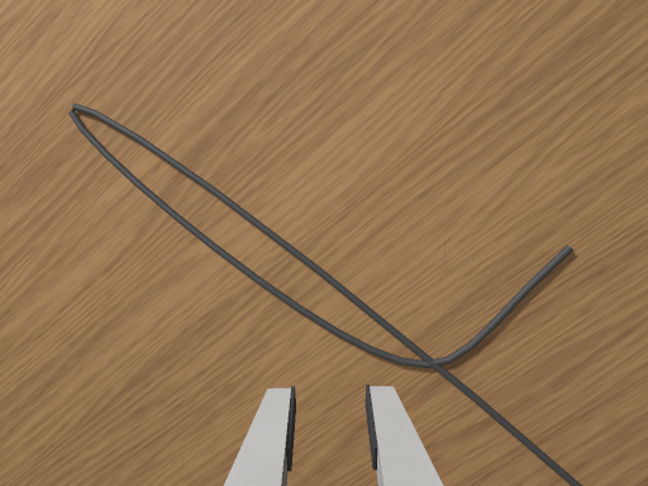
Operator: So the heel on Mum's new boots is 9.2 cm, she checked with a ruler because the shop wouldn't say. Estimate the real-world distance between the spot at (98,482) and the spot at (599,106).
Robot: 30 cm
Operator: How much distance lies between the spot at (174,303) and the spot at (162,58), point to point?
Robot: 11.8 cm
